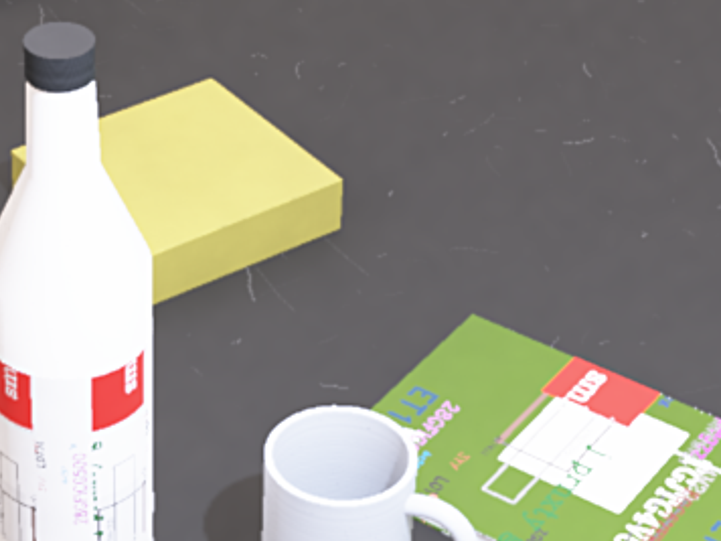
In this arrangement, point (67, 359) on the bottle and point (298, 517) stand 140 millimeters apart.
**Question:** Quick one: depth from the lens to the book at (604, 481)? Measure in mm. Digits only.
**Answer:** 1331

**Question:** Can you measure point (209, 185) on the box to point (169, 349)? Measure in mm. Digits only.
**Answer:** 118

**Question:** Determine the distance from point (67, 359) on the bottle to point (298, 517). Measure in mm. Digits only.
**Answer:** 140

